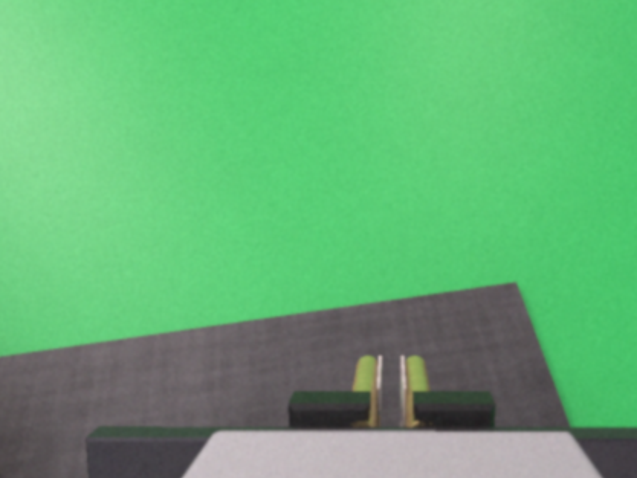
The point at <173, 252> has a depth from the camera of 24.3 cm.
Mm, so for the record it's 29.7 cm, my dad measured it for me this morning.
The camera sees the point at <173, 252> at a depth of 29.7 cm.
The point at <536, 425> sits 21.3 cm from the camera.
